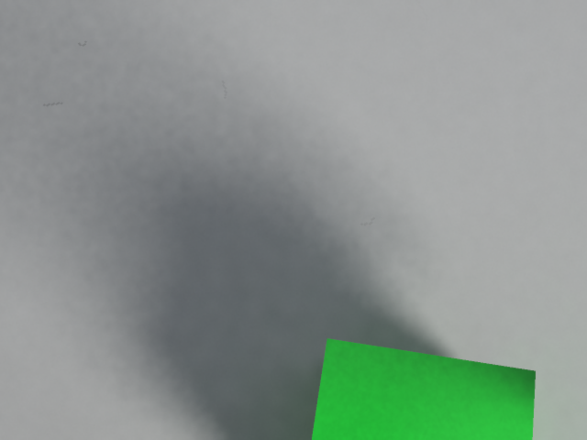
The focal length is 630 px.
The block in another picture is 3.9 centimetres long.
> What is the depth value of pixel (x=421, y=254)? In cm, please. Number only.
13
